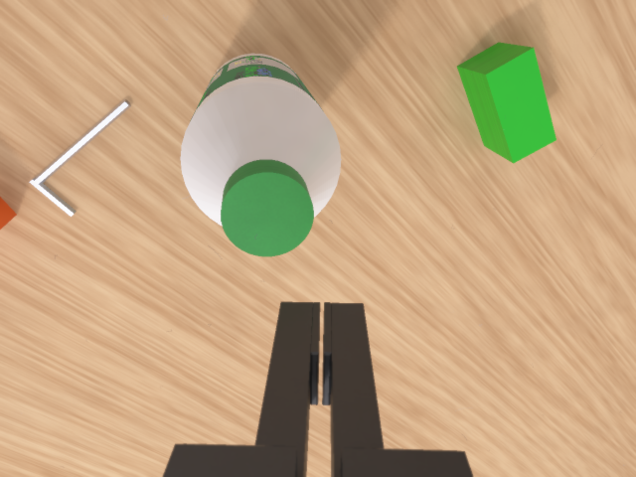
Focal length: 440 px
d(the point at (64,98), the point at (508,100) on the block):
0.272 m
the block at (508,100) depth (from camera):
0.265 m
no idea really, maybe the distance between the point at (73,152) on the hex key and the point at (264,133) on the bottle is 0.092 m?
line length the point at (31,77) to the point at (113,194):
0.083 m
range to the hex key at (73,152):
0.278 m
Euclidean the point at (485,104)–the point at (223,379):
0.308 m
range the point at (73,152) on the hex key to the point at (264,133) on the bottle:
0.185 m
